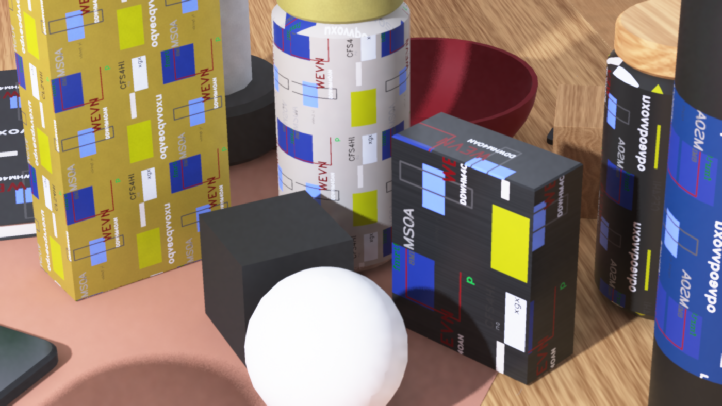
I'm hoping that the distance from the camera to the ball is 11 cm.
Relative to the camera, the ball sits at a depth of 65 cm.
